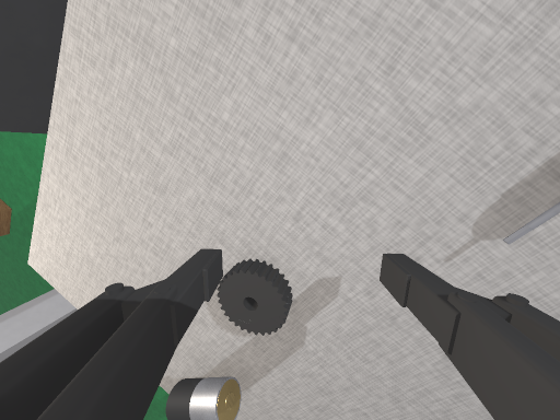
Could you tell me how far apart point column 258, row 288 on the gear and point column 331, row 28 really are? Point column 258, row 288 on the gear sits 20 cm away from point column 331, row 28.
20 cm
